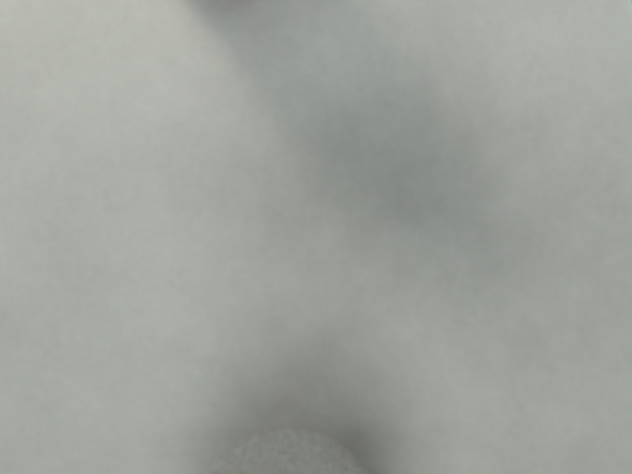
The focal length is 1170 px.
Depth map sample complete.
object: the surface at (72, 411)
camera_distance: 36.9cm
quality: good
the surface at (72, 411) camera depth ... 36.9cm
